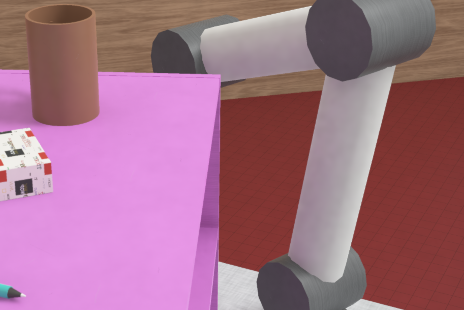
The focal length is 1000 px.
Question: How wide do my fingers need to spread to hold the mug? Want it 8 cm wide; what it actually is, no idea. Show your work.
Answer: Depth ≈ 98.6 cm
Edges: (29, 66), (97, 63)
Size in pixels = √((97 − 29)² + (66 − 63)²) = 68 px
Real size = depth × size in pixels / focal length = 98.6 × 68 / 1000 = 6.7 cm
